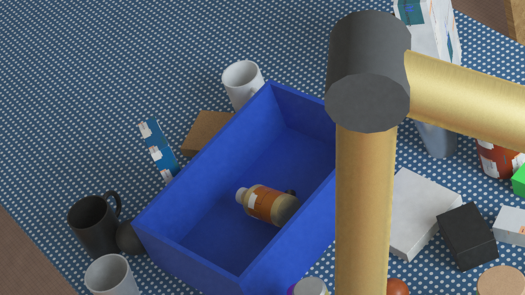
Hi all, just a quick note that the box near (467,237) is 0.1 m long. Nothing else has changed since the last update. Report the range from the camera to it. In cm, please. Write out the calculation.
True size = 10.0 cm (as stated)
Edge pixels: (454, 208), (482, 264)
Apparent size = √((482 - 454)² + (264 - 208)²) = 63 px
Focal length ≈ 1100 px
Depth = focal length × true size / apparent size = 1100 × 10.0 / 63 = 174.6 cm
